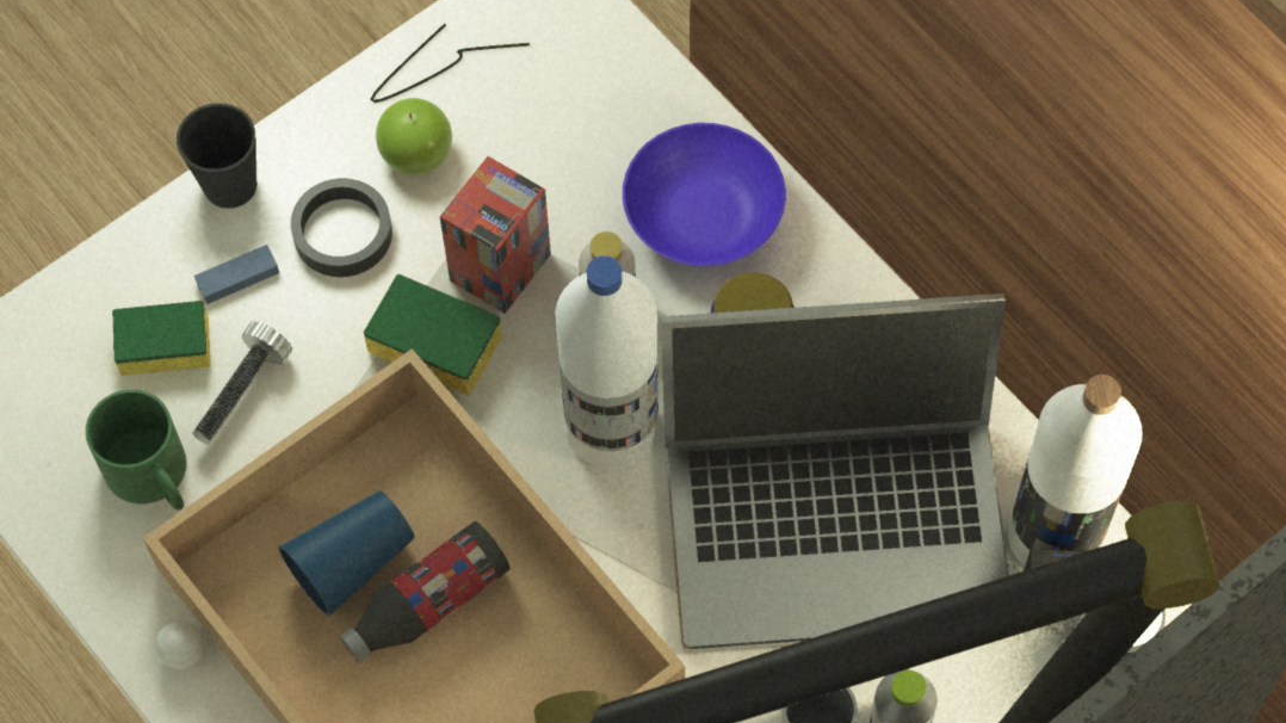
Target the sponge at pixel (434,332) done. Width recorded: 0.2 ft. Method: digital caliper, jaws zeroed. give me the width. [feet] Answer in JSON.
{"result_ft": 0.2}
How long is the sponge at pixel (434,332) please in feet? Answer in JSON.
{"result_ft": 0.3}
